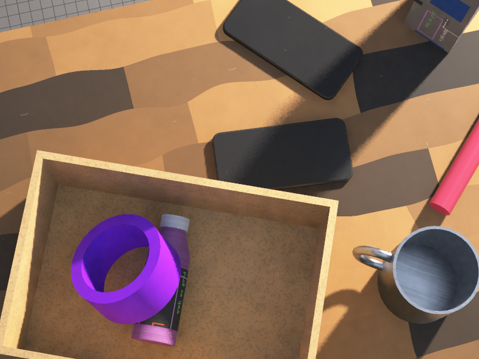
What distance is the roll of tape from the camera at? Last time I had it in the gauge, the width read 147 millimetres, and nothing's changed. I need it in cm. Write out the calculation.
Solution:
Actual span = 14.7 cm (as stated)
Edges: (89, 232), (163, 306)
Span in pixels = sqrt((163 - 89)**2 + (306 - 232)**2) = 105 px
Focal length ~ 1080 px
Distance = focal length * actual span / span in pixels = 1080 * 14.7 / 105 = 151.2 cm
